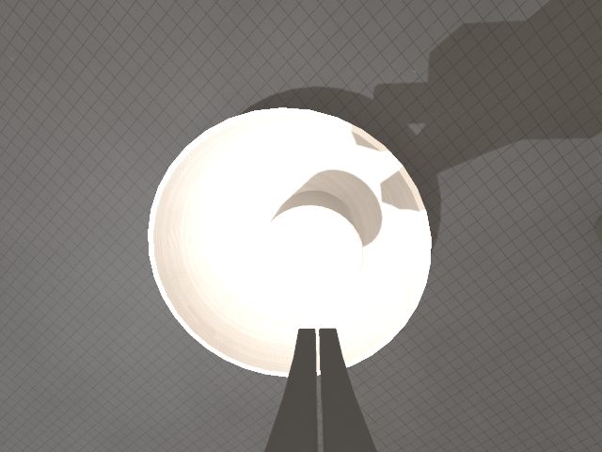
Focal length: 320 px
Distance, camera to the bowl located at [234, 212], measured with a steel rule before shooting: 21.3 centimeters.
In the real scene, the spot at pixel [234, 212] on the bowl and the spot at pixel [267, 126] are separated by 6.5 centimeters, point to point.
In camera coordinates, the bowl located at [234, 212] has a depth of 21.3 centimeters.
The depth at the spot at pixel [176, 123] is 20.5 centimeters.
